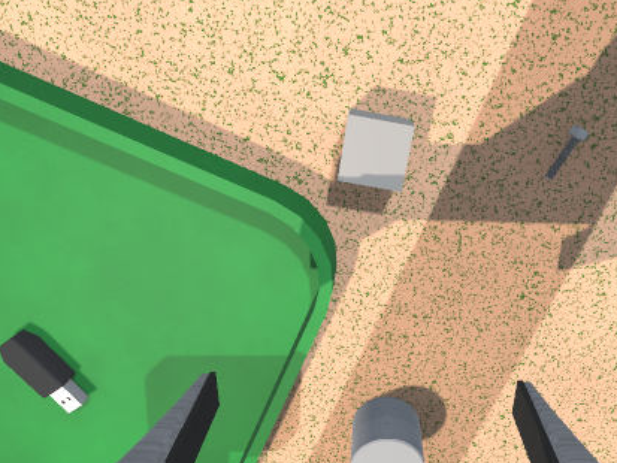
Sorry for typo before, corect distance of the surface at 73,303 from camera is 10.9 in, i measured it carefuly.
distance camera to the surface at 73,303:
10.9 in.
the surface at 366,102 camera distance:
9.1 in.
